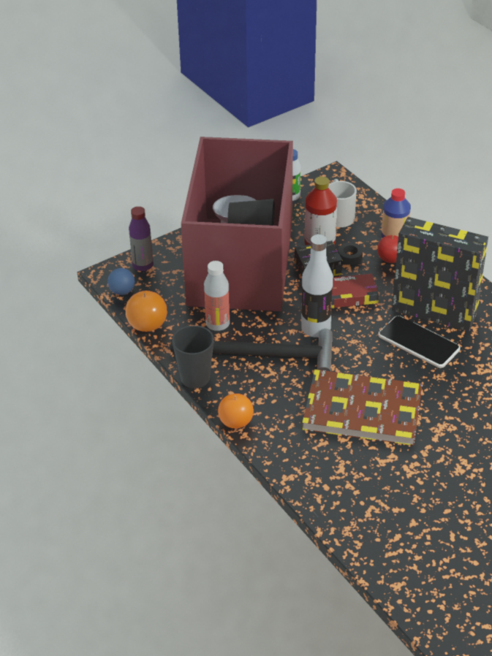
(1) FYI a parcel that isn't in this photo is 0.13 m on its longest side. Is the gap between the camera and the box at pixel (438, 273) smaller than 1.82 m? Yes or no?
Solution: no
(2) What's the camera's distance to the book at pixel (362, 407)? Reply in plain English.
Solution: The depth of the book at pixel (362, 407) is 2.36 m.
